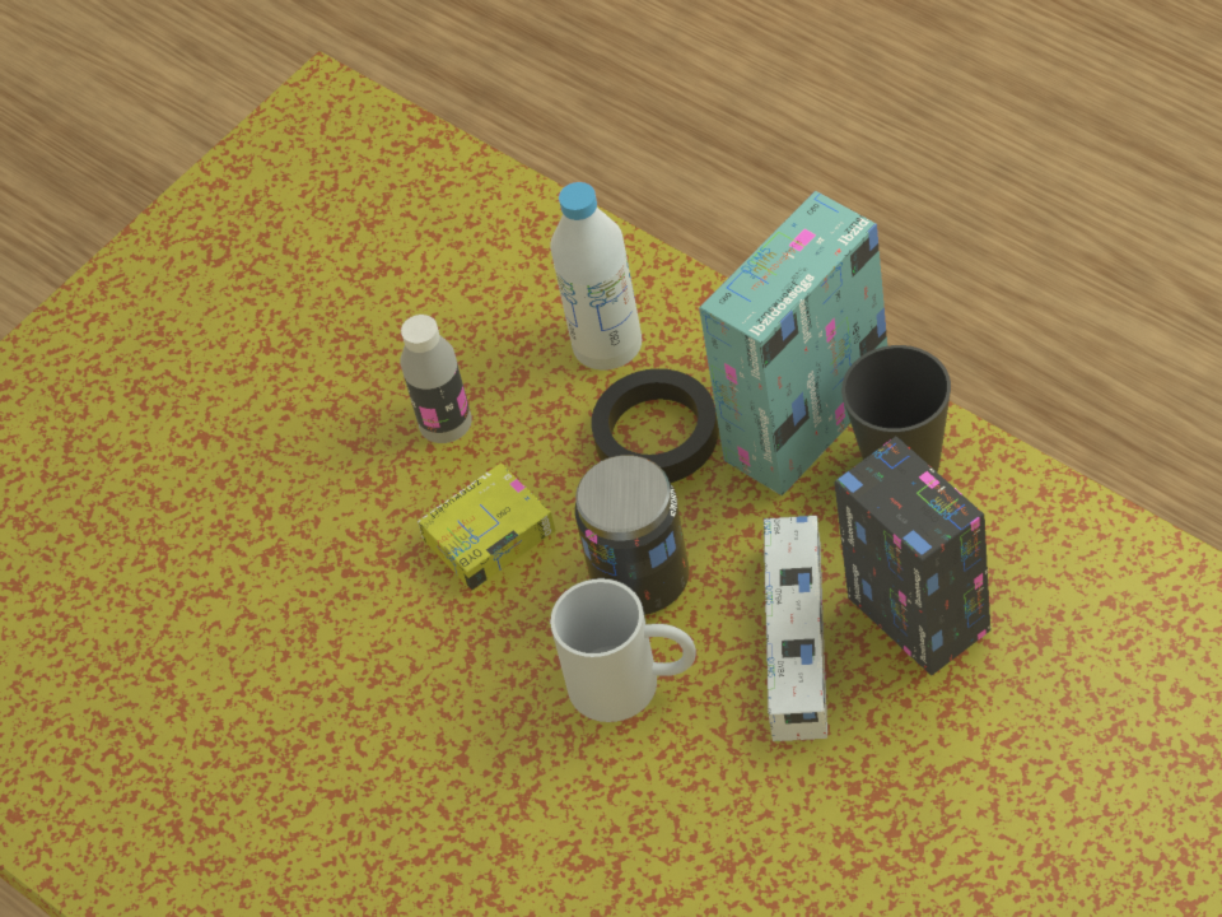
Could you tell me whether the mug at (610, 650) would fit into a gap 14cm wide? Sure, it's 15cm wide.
no

